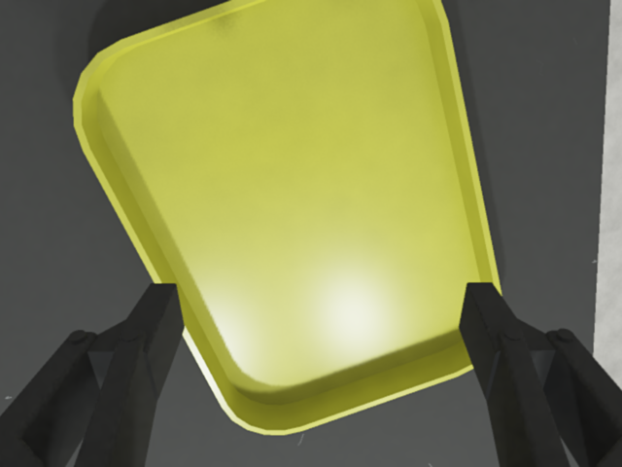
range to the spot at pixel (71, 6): 227 millimetres
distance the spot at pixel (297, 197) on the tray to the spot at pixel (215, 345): 109 millimetres
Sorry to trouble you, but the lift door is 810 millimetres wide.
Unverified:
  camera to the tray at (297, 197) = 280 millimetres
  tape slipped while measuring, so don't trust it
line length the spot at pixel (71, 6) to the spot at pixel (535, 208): 274 millimetres
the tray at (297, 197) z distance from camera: 271 millimetres
